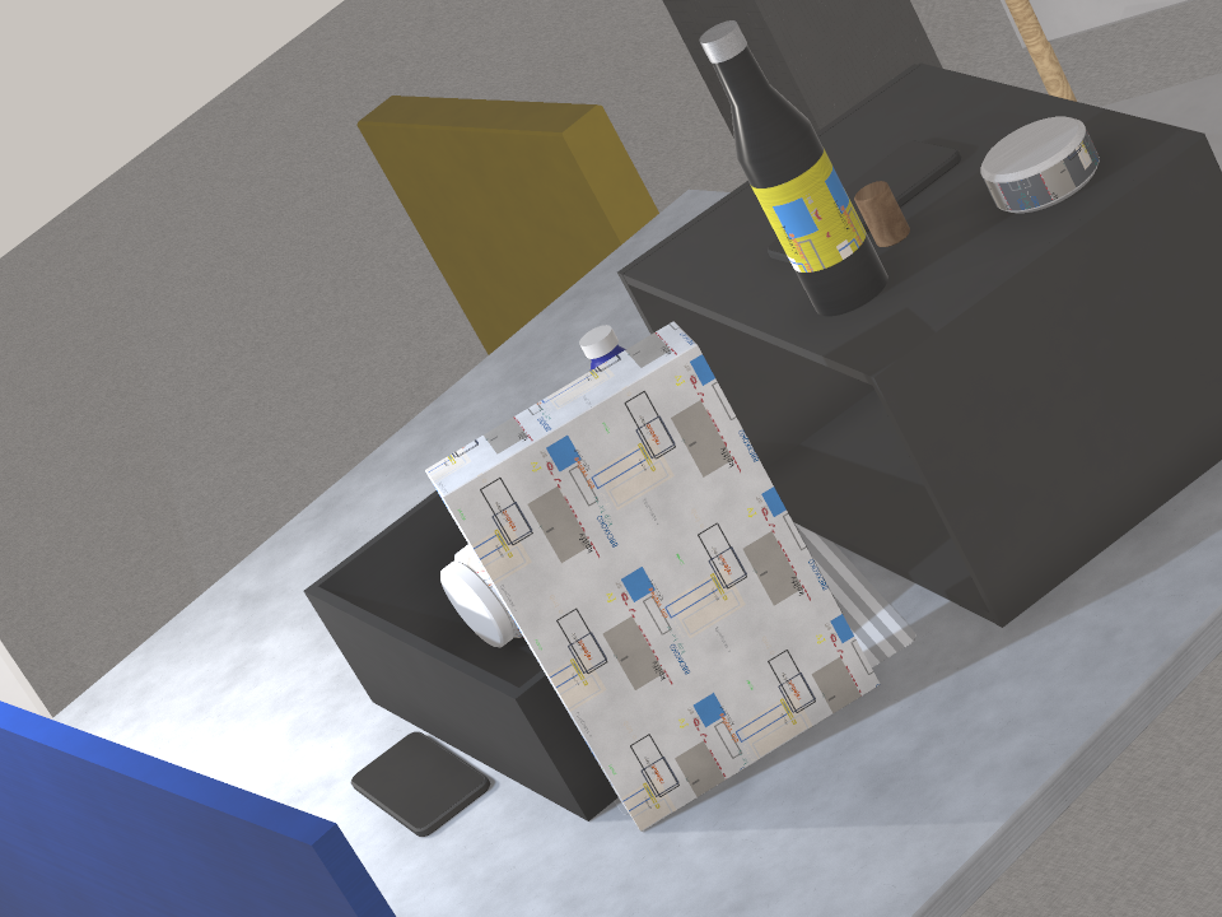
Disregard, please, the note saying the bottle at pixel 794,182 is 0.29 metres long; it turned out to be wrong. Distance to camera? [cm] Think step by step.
True span ≈ 23.7 cm
Opposite edges: (715, 25), (858, 307)
Apparent span = √((858 − 715)² + (307 − 25)²) = 316 px
Focal length ≈ 3510 px
Distance = focal length × true span ÷ apparent span = 3510 × 23.7 ÷ 316 = 263.2 cm
